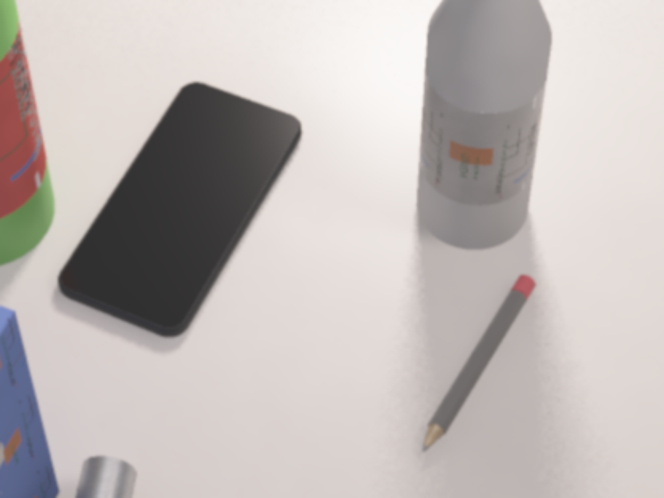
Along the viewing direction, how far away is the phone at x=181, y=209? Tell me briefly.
I'd say 99 cm.

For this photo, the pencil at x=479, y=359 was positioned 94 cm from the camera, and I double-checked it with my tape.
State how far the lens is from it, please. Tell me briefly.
It's 94 cm away.

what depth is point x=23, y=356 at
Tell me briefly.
The depth is 80 cm.

